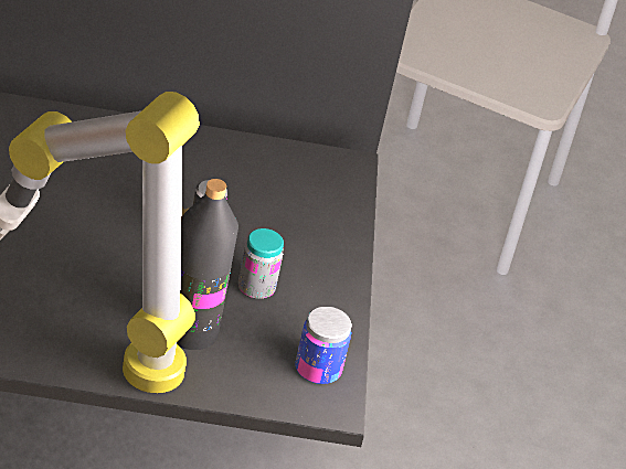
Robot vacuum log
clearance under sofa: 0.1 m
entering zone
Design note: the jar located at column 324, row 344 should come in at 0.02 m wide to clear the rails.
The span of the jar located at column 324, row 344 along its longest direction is 0.12 m.
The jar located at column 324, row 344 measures 0.08 m across.
